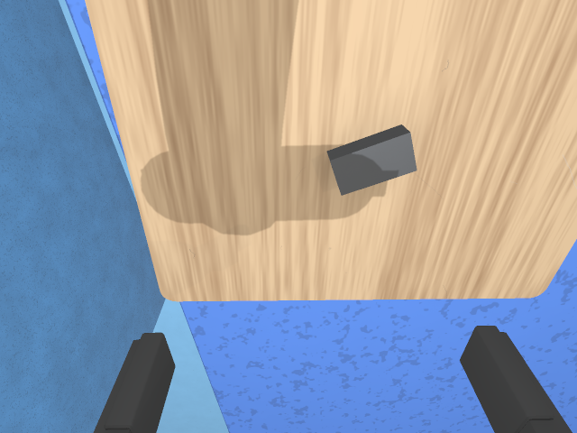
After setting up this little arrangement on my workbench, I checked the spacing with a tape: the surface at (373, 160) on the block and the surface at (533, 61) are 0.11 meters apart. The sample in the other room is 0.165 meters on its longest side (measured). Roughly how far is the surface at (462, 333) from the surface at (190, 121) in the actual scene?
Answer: It comes to 0.323 meters.
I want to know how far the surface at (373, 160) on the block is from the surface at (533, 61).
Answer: No need to estimate: it's 0.11 meters.
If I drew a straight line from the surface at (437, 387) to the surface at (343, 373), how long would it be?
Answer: It comes to 0.119 meters.
